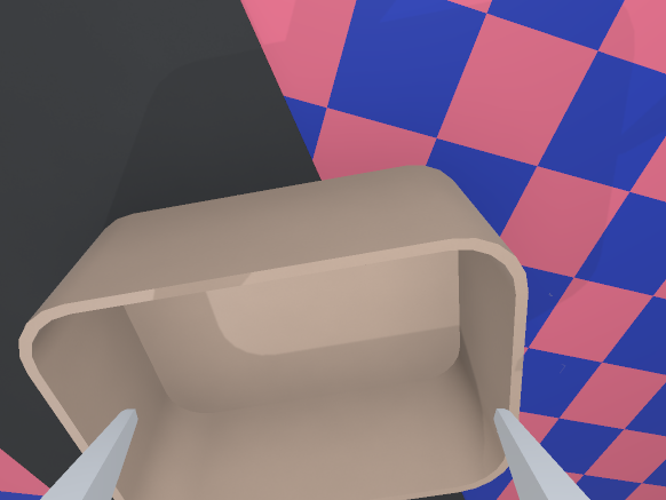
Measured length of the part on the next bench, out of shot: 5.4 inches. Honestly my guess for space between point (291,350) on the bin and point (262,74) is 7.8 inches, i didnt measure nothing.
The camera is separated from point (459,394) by 8.1 inches.
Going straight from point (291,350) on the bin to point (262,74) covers 4.7 inches.
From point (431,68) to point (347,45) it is 1.2 inches.
